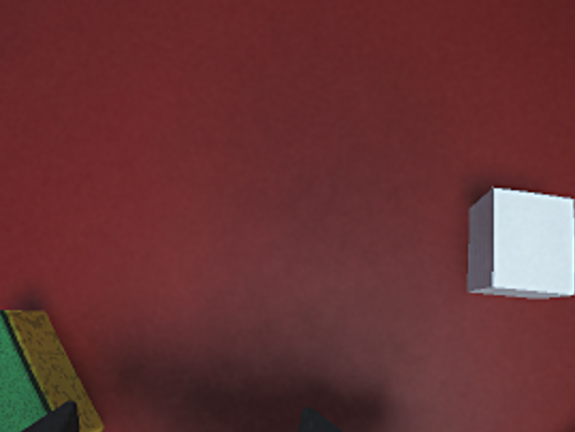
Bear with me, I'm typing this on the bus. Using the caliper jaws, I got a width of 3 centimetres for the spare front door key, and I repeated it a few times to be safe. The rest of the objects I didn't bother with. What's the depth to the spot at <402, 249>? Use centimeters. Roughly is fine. 18 centimetres.
